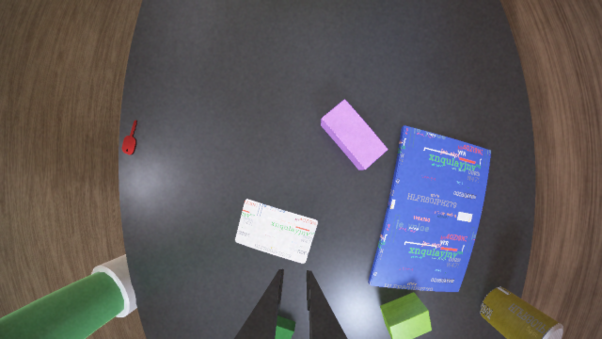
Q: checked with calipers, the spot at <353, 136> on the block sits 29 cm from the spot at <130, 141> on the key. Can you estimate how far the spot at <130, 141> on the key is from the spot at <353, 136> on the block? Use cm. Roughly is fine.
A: 29
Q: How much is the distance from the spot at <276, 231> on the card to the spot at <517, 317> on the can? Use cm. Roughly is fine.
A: 32
